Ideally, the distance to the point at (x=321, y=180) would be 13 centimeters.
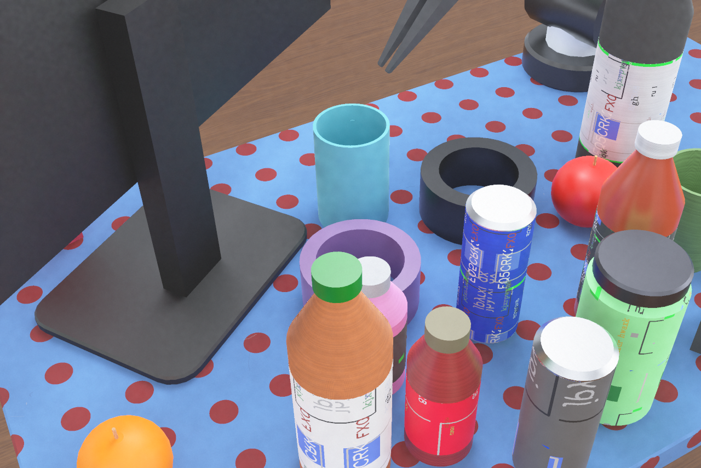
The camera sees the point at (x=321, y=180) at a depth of 77.8 centimeters.
